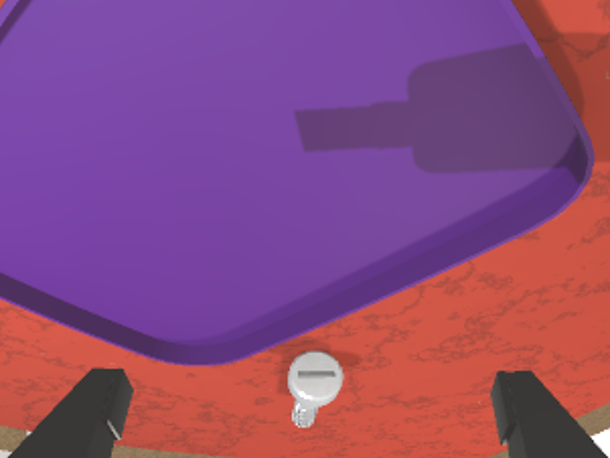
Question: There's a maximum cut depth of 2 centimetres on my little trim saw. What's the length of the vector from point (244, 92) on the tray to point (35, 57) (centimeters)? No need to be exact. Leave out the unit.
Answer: 8

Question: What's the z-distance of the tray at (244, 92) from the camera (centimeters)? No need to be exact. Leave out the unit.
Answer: 20

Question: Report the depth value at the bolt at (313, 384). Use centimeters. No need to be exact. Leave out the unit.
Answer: 38

